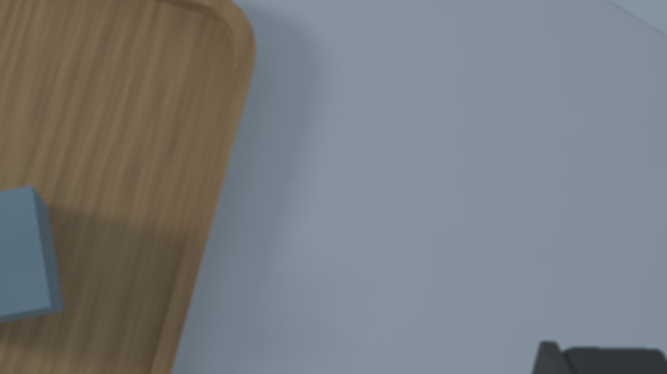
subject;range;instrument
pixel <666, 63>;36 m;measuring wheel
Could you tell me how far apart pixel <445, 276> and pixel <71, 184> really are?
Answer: 13.4 cm
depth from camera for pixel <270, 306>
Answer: 31.9 cm
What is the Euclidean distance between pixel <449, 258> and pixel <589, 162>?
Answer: 6.3 cm
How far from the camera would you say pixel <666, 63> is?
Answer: That 36 m doesn't fit this picture. I'd estimate 36 cm.
